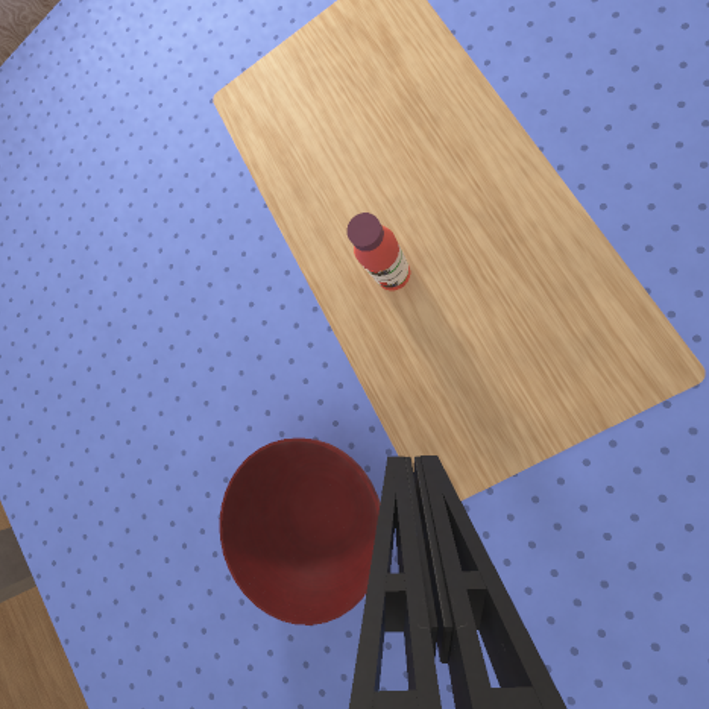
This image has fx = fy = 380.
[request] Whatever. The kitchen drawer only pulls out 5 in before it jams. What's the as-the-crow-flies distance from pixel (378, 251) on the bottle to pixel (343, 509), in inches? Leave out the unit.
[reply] 11.4
